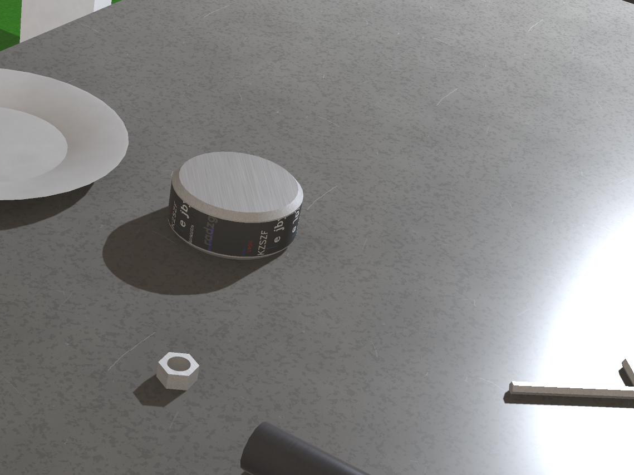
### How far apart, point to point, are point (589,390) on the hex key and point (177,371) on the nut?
Roughly 239 mm.

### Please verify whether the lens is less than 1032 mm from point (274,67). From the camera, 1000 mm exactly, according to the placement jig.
Yes.

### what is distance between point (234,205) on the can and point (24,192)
It comes to 128 mm.

